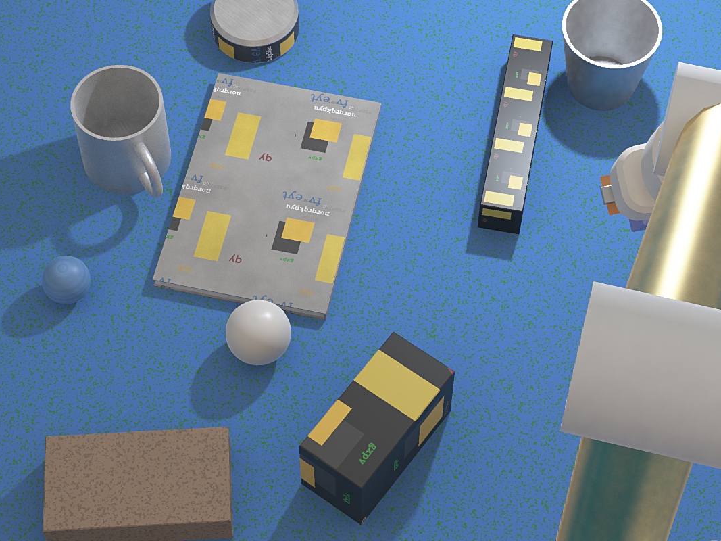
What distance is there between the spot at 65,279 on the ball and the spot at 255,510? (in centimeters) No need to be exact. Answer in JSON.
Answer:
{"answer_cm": 26}
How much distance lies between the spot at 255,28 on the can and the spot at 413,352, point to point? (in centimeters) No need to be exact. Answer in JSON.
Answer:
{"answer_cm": 40}
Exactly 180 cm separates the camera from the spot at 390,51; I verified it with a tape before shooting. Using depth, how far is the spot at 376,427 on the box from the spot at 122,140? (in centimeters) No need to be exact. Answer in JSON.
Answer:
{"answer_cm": 36}
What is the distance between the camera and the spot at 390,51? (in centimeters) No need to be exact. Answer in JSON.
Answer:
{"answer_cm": 180}
